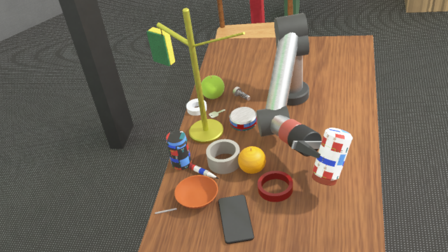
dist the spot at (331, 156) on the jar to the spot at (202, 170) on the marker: 0.39 m
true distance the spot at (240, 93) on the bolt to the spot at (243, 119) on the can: 0.16 m
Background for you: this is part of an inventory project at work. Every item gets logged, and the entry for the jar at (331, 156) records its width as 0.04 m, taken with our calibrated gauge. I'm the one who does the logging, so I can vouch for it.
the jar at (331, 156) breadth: 0.04 m
